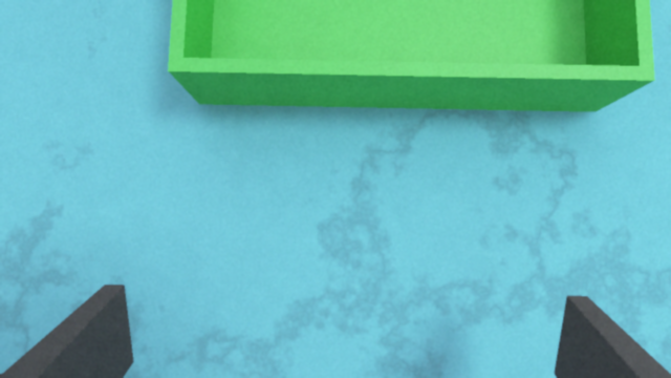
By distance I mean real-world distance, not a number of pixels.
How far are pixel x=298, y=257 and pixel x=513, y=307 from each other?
roughly 7.3cm
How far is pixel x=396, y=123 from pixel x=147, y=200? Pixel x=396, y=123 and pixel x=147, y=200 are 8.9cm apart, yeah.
8.9cm
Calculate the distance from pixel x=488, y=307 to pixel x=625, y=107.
roughly 8.4cm
